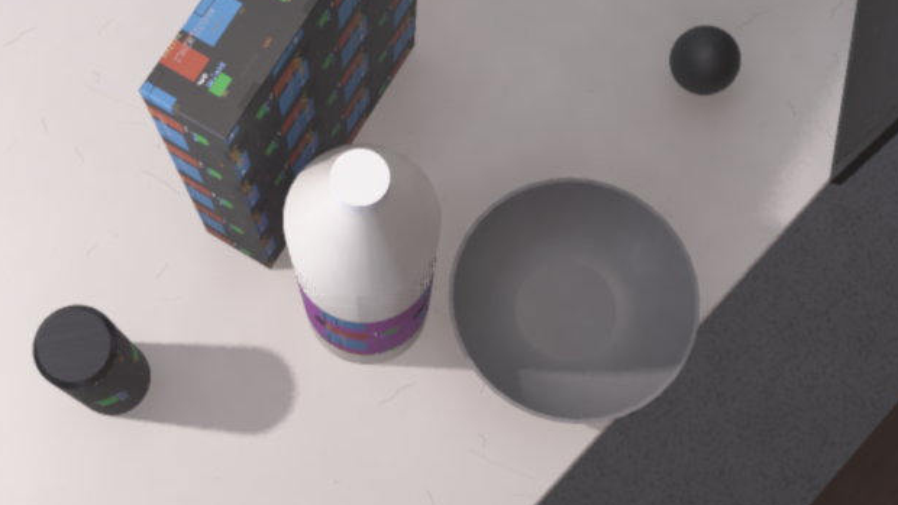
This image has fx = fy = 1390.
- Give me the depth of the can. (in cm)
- Approximately 85.4 centimeters
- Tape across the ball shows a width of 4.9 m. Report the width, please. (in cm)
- 4.9 m can't be right. It looks like about 4.9 centimeters.
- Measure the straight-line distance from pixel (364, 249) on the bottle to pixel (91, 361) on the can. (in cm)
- Approximately 21.7 centimeters
